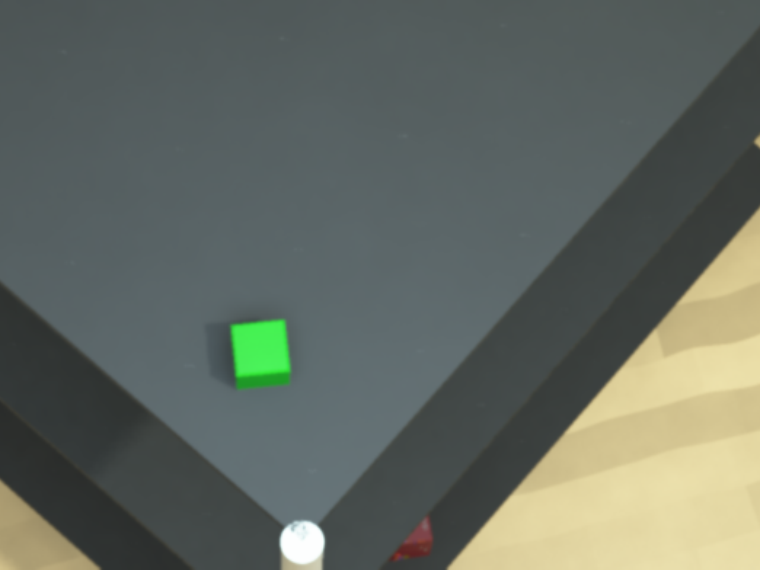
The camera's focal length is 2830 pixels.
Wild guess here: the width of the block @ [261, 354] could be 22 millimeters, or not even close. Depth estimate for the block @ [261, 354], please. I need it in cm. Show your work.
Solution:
Physical size ~ 2.0 cm
Endpoints: (233, 357), (287, 352)
Apparent size = sqrt((287 - 233)**2 + (357 - 352)**2) = 54 px
Depth = focal length * physical size / apparent size = 2830 * 2.0 / 54 = 104.8 cm
